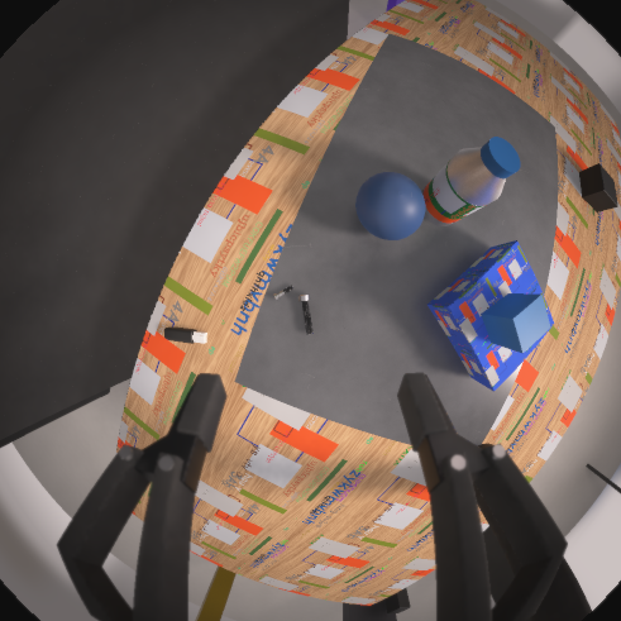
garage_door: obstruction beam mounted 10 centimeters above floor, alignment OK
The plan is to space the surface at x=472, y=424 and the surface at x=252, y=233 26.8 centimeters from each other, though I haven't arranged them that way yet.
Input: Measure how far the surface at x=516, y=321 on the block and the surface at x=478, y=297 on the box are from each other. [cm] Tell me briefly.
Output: Straight line: 5.2 centimeters.
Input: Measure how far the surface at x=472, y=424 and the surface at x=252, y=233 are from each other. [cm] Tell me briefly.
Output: ~35.8 centimeters
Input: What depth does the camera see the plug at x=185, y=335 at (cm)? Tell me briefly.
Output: Estimated at 25.8 centimeters.
